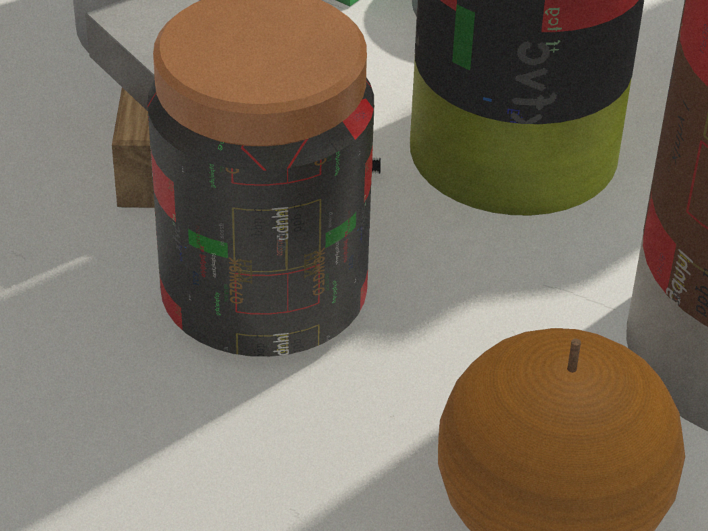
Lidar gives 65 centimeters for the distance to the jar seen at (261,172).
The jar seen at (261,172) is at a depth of 65 centimeters.
